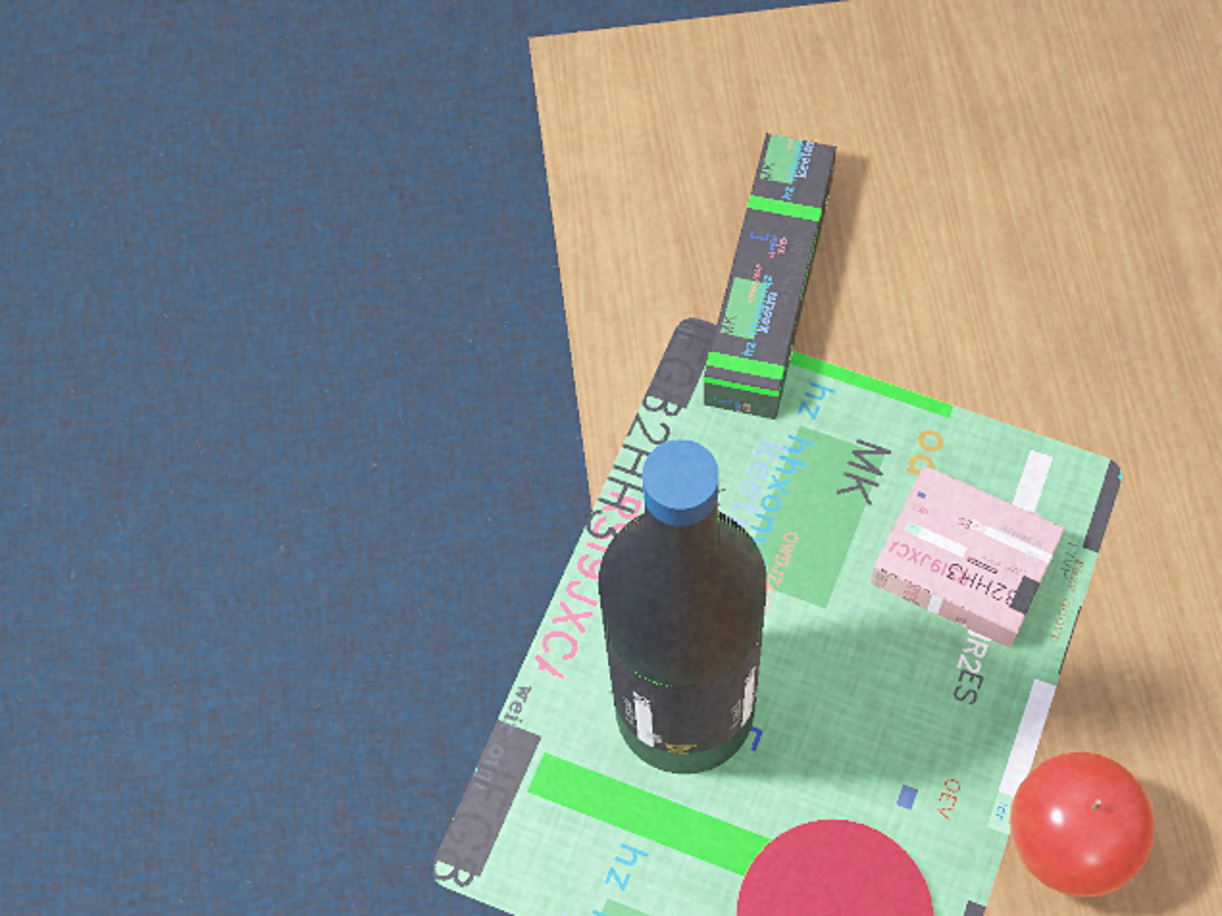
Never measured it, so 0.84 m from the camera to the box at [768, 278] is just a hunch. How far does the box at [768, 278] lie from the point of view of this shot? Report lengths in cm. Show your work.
Physical size ~ 4.5 cm
Edge pixels: (731, 266), (806, 284)
Size in pixels = sqrt((806 - 731)**2 + (284 - 266)**2) = 77 px
Focal length ~ 1790 px
Distance = focal length * physical size / size in pixels = 1790 * 4.5 / 77 = 104.6 cm
